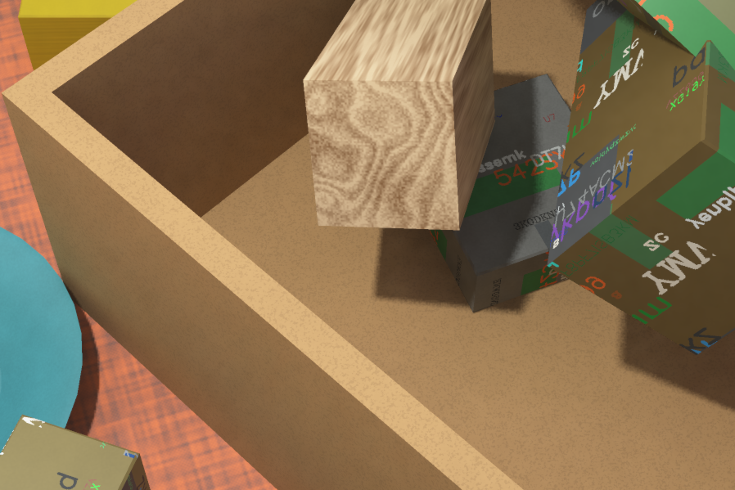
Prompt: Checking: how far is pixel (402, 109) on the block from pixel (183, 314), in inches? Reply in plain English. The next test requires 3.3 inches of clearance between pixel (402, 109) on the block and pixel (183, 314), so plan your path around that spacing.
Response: That's roughly 3.8 inches.

